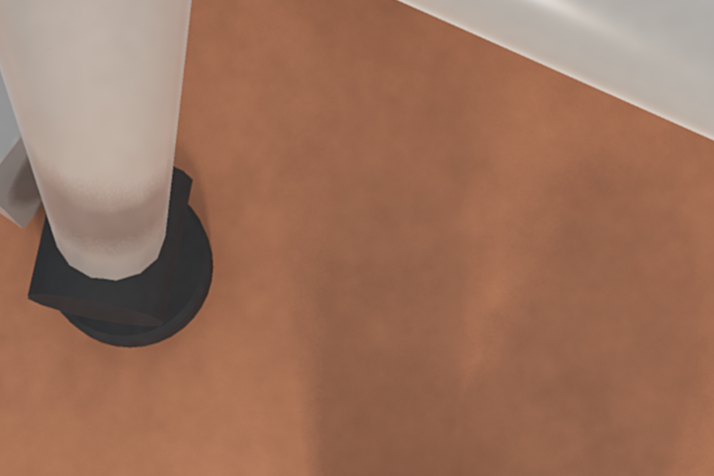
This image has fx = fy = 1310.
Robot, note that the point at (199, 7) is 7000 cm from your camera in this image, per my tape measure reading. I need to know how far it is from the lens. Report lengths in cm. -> I think there's been a mix-up: it looks like 96.6 cm, not 7000 cm.
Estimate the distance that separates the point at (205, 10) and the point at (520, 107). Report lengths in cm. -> 24.3 cm
